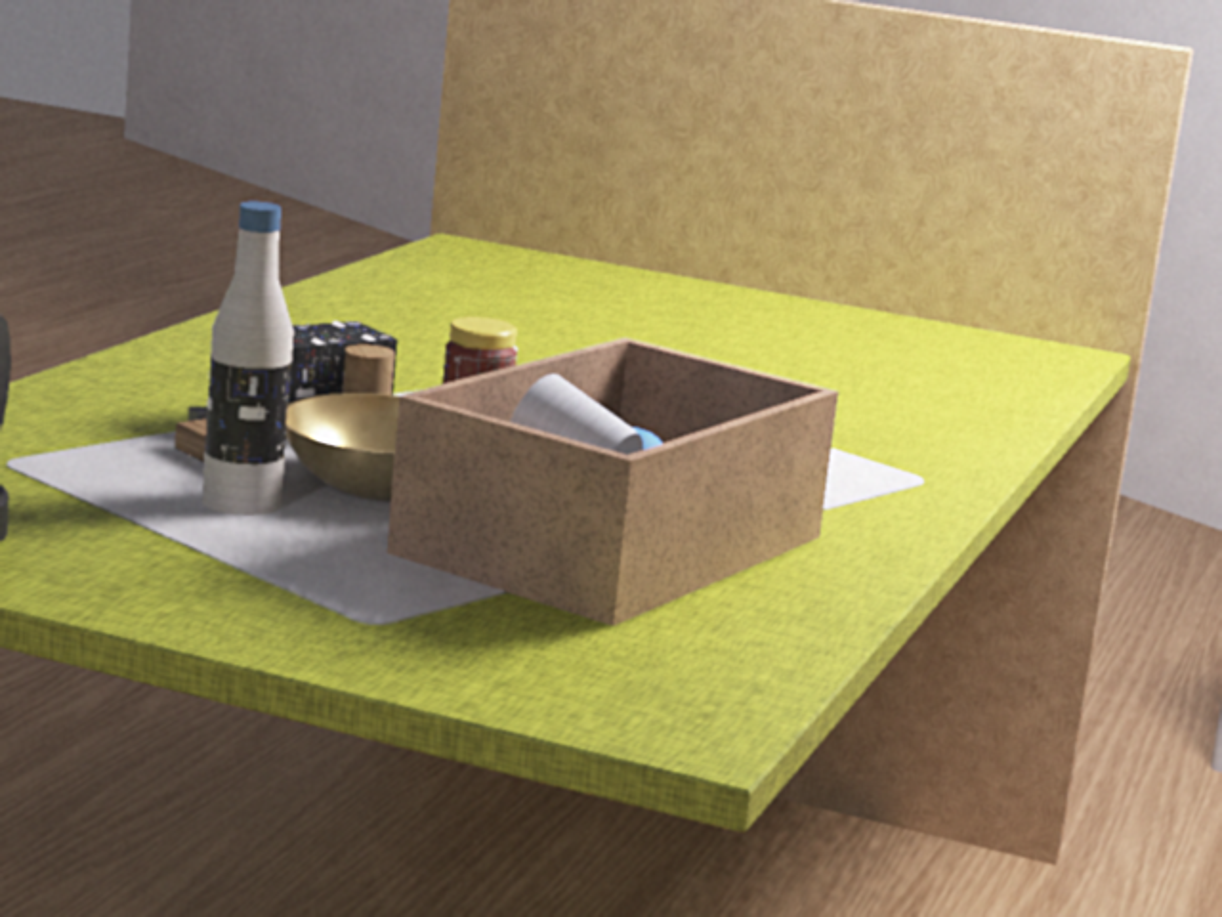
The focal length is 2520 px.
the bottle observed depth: 6.1 feet.
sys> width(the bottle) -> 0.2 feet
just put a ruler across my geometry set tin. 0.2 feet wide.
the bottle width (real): 0.2 feet.
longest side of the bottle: 0.8 feet.
